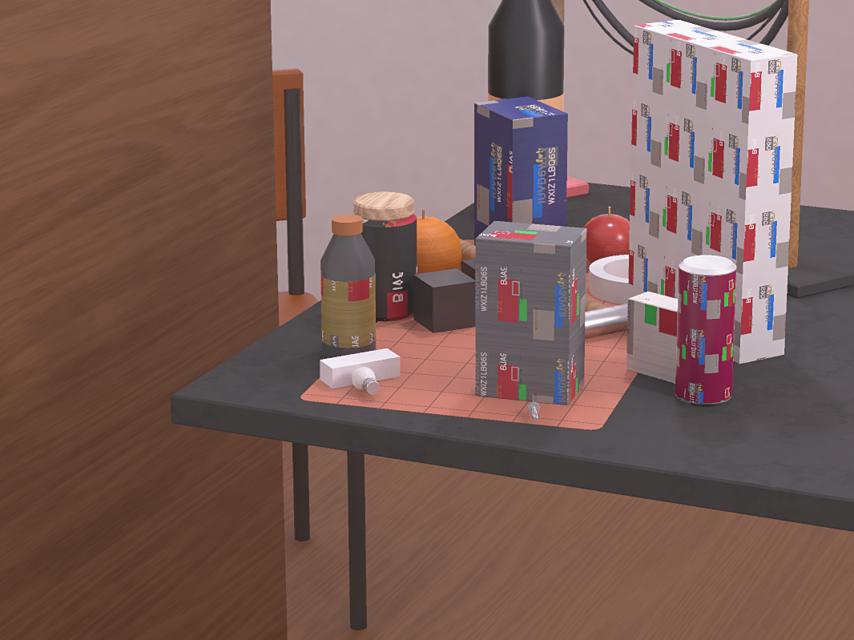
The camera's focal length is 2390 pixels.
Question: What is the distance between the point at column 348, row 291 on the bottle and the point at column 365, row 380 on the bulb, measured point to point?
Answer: I'd say 0.12 m.

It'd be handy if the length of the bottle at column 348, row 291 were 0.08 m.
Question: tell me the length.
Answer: I'd put the bottle at column 348, row 291 at 0.14 m.

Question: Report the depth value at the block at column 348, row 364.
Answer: Looks like 2.28 m.

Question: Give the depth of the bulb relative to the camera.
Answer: Approximately 2.25 m.

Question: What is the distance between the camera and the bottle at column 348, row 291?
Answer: That's 2.33 m.

